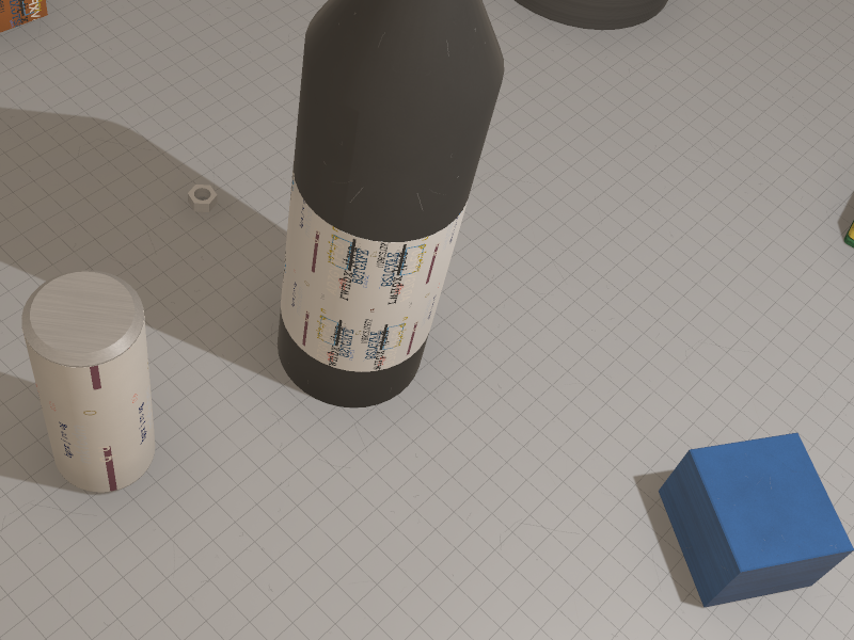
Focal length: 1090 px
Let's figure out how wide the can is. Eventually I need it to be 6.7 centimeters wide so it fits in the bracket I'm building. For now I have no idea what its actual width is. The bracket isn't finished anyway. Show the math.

Distance: about 51.2 cm
Edge pixels: (39, 394), (148, 367)
Span in pixels = sqrt((148 - 39)^2 + (394 - 367)^2) = 112 px
True span = distance * span in pixels / focal length = 51.2 * 112 / 1090 = 5.3 cm
